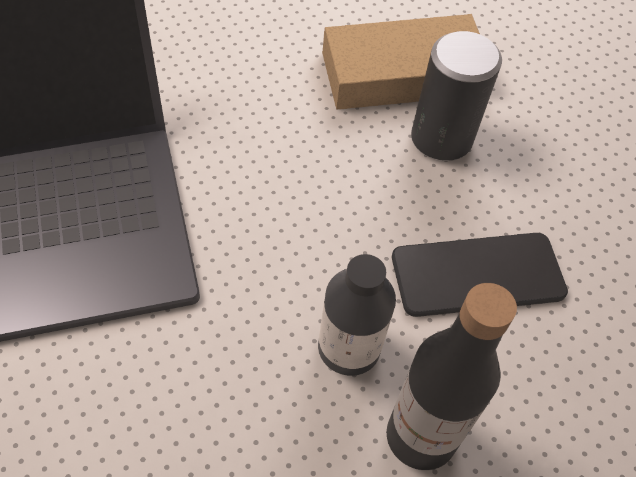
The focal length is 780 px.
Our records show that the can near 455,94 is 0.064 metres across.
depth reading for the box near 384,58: 0.835 metres
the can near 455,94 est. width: 0.064 metres
